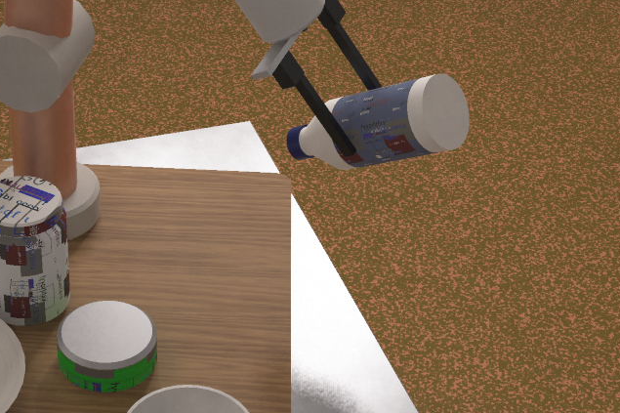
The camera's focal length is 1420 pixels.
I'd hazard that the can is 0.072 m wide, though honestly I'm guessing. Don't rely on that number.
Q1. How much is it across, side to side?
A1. 0.082 m.

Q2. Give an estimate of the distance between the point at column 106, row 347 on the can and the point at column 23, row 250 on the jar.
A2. 0.107 m.

